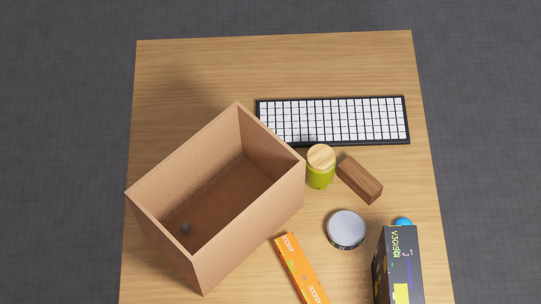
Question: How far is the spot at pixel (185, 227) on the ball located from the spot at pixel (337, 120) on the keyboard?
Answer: roughly 0.44 m

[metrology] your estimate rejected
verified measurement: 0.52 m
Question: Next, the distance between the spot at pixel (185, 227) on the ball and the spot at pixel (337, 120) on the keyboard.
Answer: Straight line: 0.52 m.

